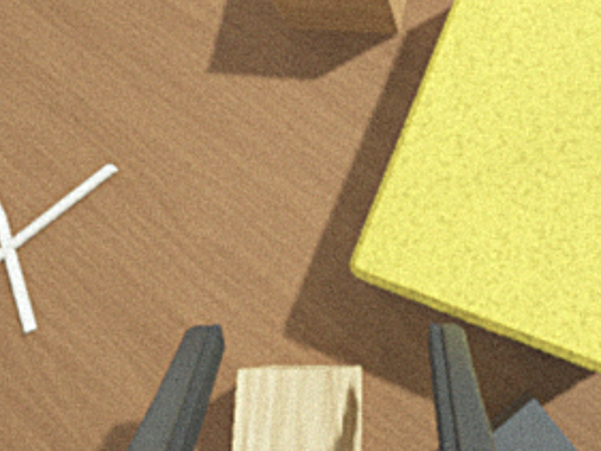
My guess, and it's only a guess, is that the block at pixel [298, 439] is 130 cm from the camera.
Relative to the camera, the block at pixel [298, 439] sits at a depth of 13 cm.
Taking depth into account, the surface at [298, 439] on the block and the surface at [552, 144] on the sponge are 9 cm apart.
